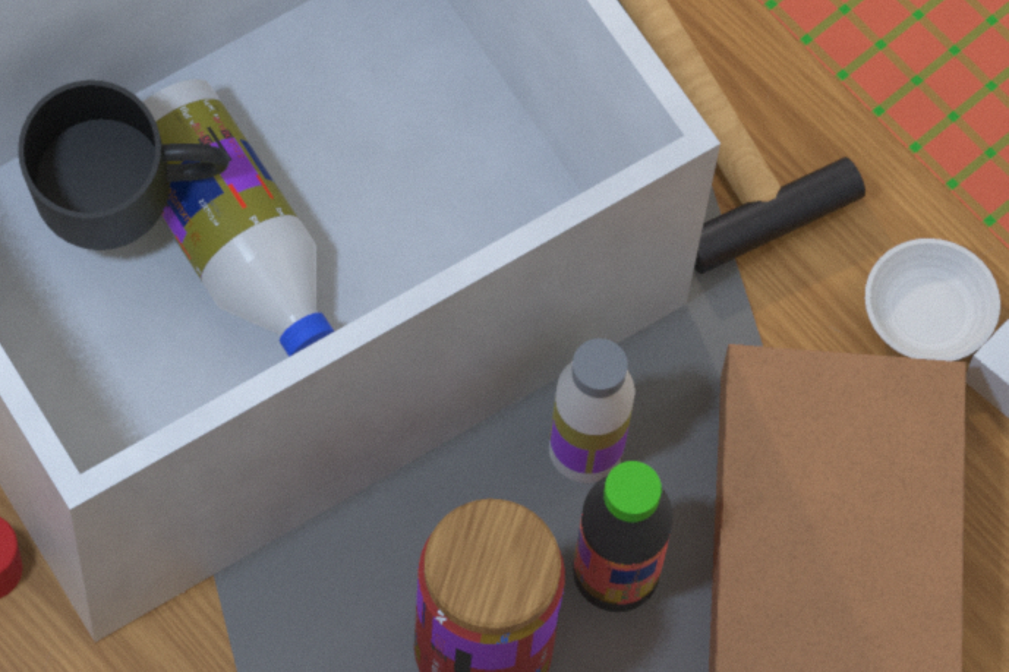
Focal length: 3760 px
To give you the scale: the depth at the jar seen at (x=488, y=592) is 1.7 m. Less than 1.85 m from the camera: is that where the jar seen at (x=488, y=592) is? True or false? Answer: true
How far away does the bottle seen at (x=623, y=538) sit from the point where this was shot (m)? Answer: 1.75 m.
